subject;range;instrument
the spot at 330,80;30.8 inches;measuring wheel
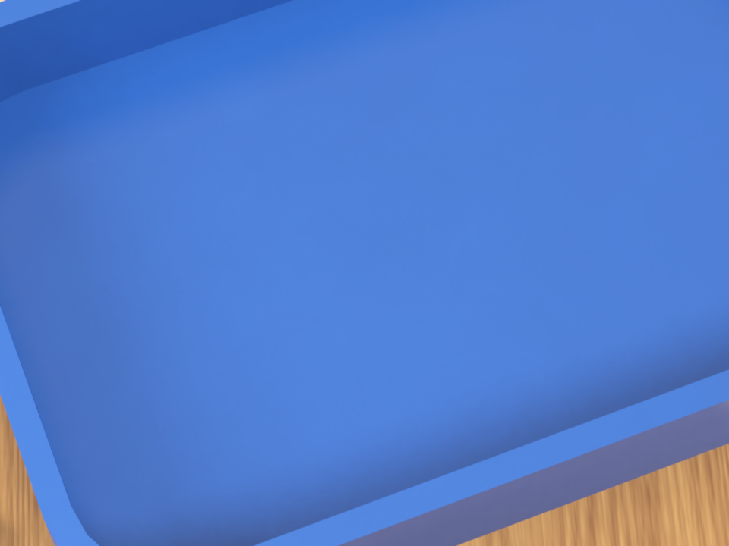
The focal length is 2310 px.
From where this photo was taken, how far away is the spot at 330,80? 30.8 inches
